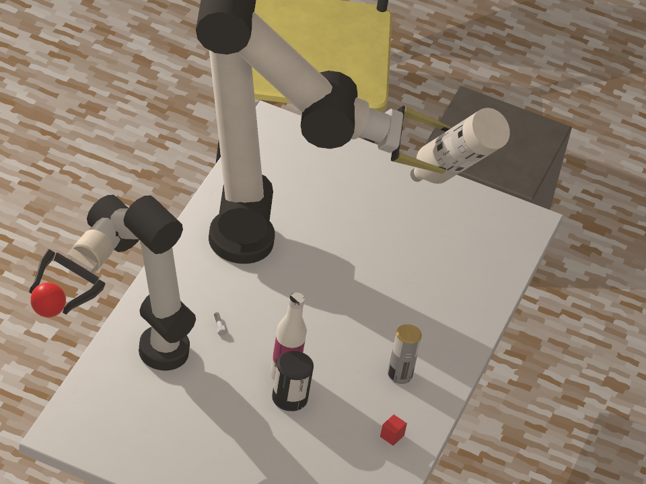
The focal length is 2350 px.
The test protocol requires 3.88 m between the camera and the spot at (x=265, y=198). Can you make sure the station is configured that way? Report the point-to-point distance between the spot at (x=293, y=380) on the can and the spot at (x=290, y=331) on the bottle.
Roughly 0.1 m.
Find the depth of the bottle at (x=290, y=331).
The bottle at (x=290, y=331) sits about 4.73 m away.
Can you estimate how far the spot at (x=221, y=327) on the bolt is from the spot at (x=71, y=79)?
~1.96 m
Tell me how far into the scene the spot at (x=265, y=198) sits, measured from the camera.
The camera is 5.01 m from the spot at (x=265, y=198).
